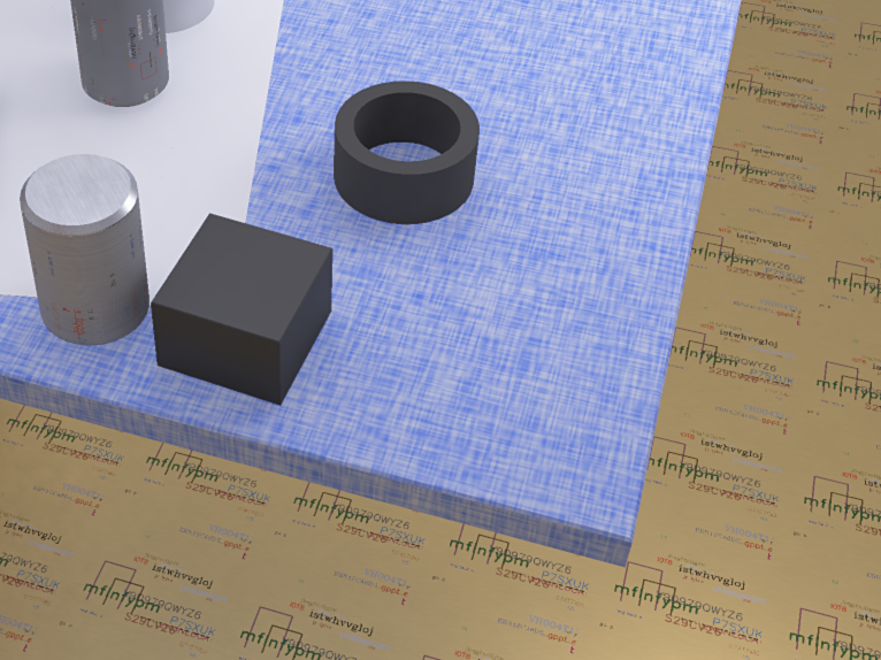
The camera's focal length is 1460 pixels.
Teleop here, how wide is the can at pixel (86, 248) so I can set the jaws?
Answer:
about 7.1 cm
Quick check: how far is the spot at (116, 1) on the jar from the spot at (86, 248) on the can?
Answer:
about 24.5 cm
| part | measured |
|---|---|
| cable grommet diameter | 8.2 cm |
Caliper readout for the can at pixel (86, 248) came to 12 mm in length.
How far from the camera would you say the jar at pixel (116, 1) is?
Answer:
about 106.3 cm
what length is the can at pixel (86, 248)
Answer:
It looks closer to 12.5 cm, so I'd double-check that 12 mm.
